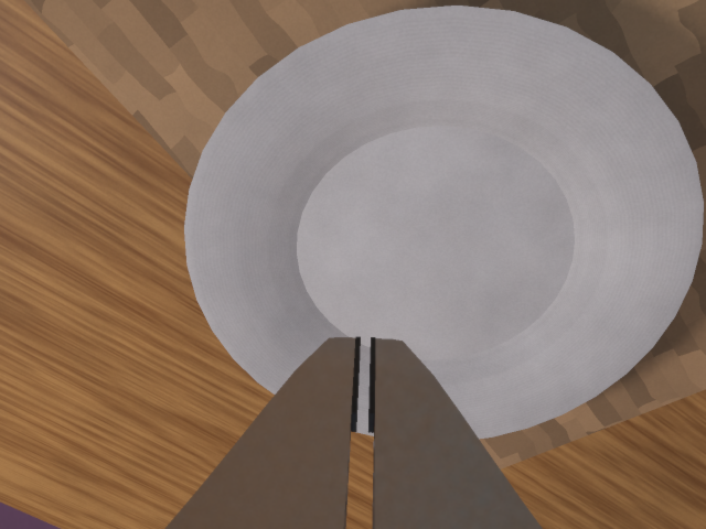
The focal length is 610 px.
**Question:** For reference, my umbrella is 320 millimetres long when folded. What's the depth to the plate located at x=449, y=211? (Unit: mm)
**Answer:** 226

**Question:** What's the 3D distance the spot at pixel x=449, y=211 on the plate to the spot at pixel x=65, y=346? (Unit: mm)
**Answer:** 185

